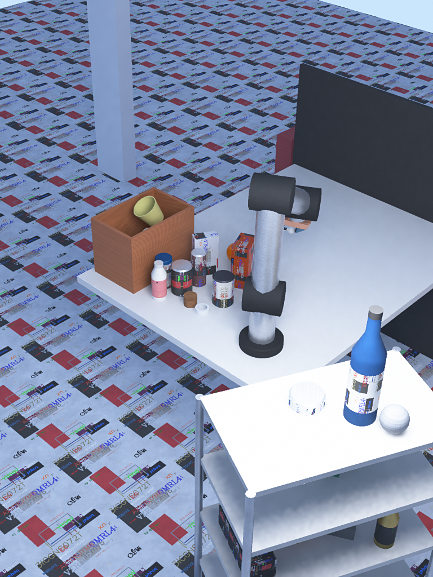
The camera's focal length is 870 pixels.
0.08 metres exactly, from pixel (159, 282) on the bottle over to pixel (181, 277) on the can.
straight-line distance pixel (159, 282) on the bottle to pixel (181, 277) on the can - 0.08 metres
